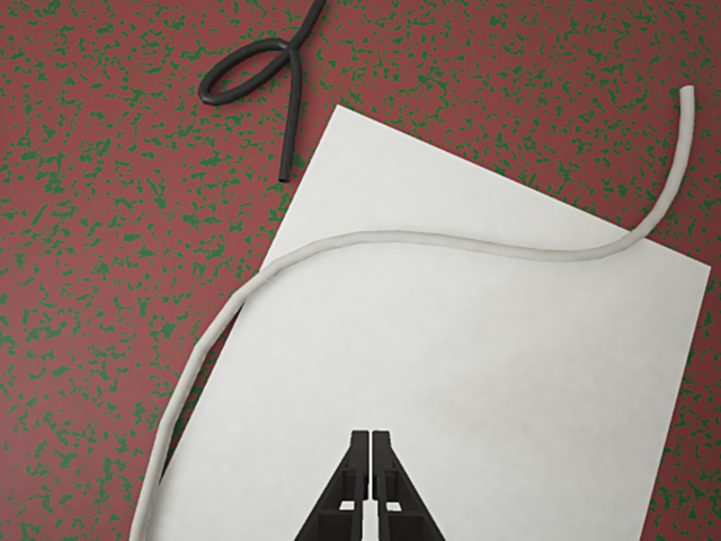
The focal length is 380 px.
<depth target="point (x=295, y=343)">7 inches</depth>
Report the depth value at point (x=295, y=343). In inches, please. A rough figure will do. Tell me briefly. The depth is 7 inches.
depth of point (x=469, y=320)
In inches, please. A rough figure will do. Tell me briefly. Depth: 7 inches.
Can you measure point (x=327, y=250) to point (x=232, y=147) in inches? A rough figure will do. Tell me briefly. Straight line: 3 inches.
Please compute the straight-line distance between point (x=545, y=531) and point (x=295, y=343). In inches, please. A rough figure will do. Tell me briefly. 6 inches
